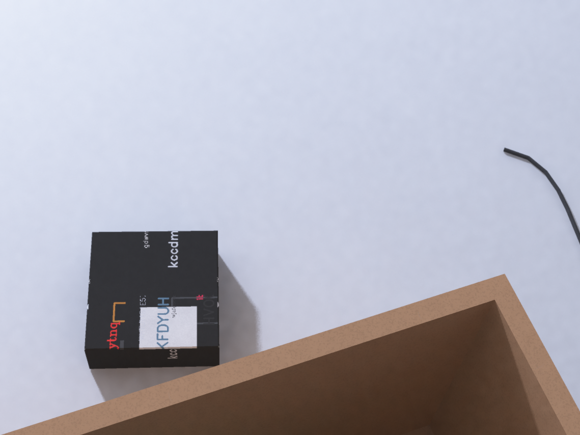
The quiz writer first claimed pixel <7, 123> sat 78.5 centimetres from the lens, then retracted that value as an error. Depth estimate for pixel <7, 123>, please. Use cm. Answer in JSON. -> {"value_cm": 69.9}
